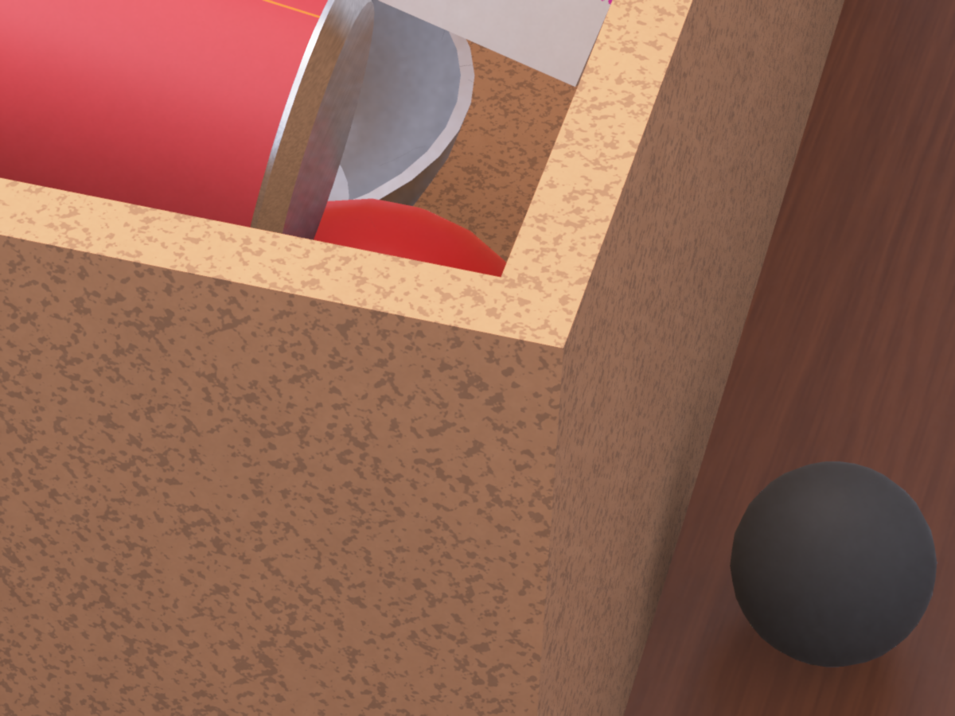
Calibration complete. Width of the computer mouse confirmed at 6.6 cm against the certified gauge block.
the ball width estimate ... 3.9 cm
